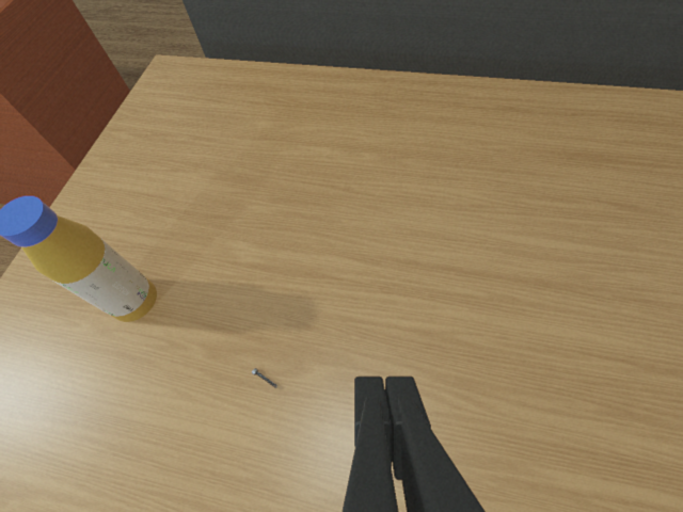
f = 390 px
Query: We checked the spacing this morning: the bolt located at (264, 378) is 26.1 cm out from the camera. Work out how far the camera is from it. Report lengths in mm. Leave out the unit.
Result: 261
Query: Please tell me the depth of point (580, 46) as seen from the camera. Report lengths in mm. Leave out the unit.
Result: 446
